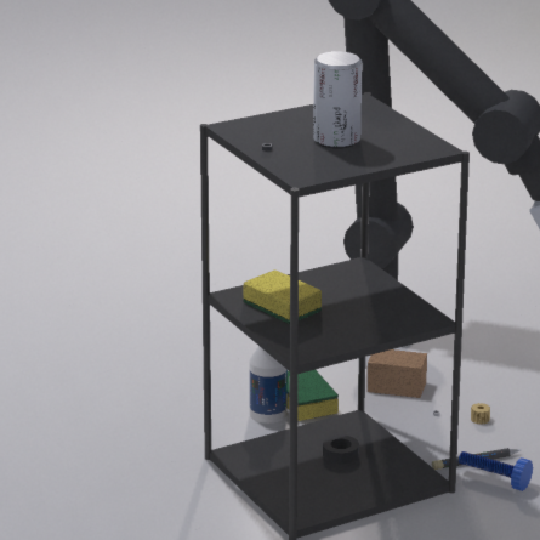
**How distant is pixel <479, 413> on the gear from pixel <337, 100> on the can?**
I'd say 0.67 m.

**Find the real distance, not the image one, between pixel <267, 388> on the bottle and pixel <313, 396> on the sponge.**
They're about 0.08 m apart.

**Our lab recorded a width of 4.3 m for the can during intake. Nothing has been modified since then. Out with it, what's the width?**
4.3 m can't be right. It looks like about 0.06 m.

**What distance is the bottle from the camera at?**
About 3.39 m from the camera.

